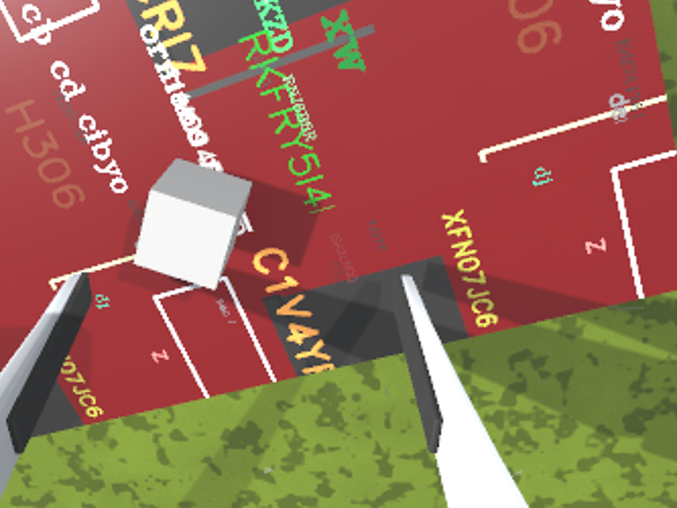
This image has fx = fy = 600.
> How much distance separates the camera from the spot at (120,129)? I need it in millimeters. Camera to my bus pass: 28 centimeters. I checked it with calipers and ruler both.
143 mm.
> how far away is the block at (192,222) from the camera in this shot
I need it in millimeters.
133 mm.
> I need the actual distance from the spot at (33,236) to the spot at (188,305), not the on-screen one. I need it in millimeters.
47 mm.
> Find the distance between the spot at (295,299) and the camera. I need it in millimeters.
166 mm.
